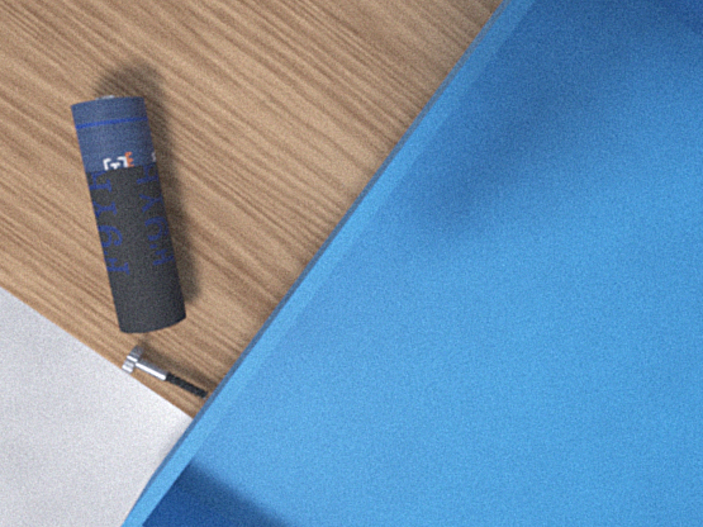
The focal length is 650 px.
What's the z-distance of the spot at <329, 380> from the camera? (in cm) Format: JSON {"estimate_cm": 21.8}
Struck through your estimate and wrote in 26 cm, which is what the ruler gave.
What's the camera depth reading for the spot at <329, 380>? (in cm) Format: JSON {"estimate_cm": 26}
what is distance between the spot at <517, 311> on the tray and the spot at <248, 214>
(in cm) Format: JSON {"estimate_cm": 11.1}
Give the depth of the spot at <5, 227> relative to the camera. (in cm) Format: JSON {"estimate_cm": 25.3}
